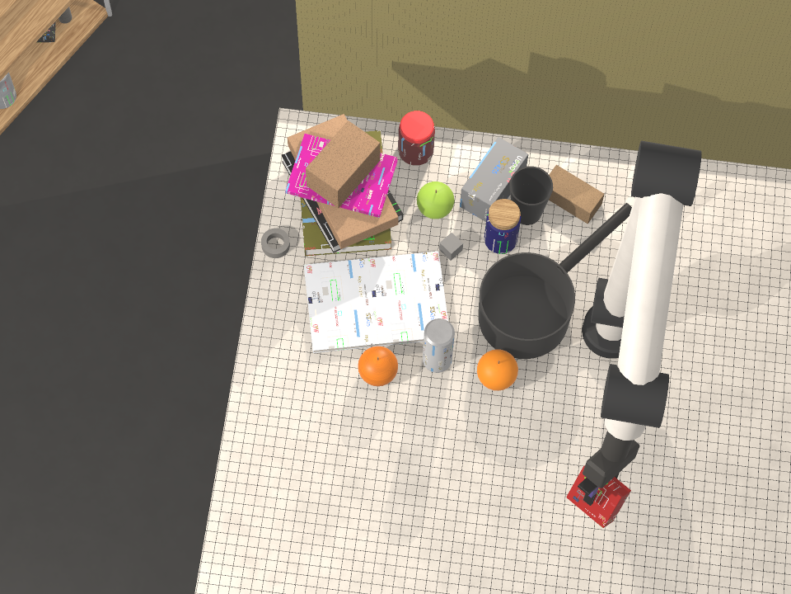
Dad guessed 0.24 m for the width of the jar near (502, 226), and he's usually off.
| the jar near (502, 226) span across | 0.06 m |
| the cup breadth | 0.08 m |
